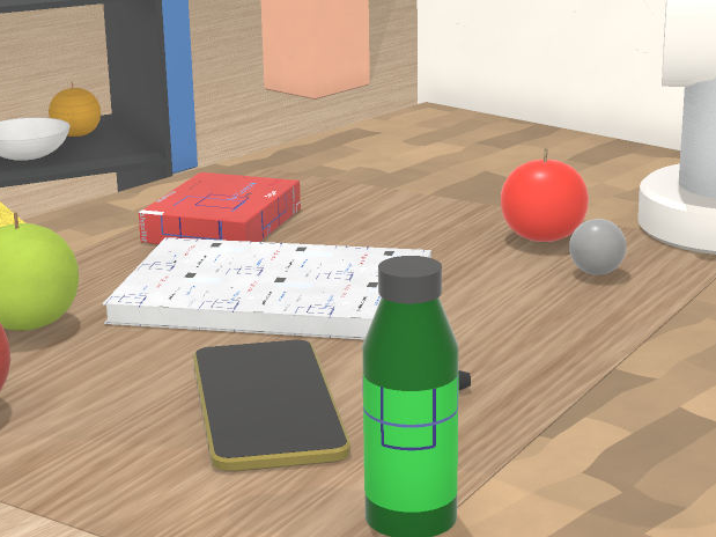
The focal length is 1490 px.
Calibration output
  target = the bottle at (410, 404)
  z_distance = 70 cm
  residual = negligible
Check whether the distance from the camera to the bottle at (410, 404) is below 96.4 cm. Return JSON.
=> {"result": true}
